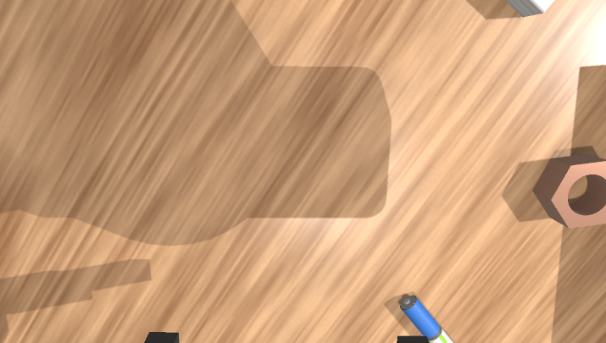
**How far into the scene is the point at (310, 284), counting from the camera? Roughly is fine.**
25 centimeters

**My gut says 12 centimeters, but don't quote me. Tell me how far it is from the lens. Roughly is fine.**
25 centimeters

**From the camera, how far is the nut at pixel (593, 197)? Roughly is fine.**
23 centimeters

